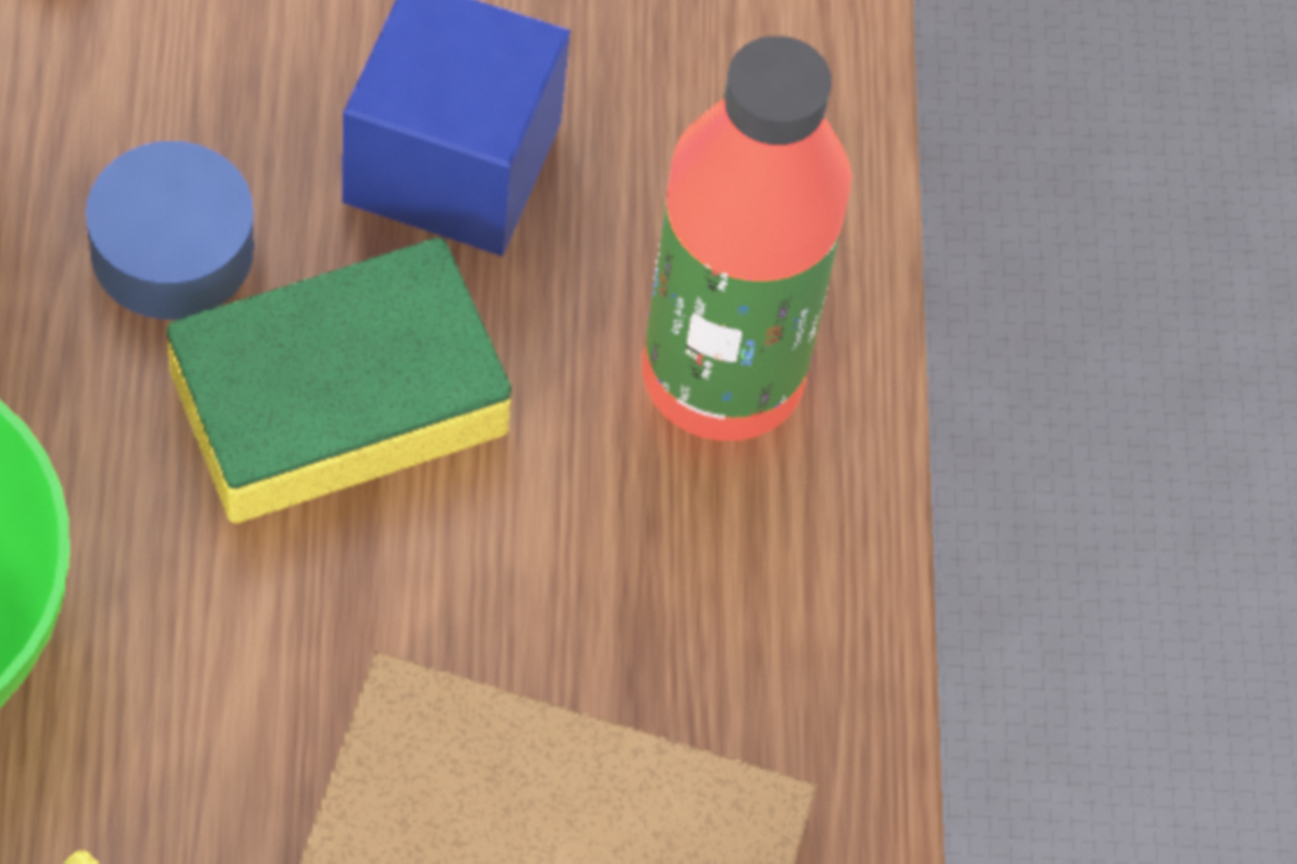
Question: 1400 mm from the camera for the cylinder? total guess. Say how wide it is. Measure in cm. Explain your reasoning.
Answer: Distance ≈ 120.6 cm
Edge pixels: (89, 230), (253, 230)
Apparent size = 253 - 89 = 164 px
Focal length ≈ 3670 px
Actual size = distance × apparent size / focal length = 120.6 × 164 / 3670 = 5.4 cm
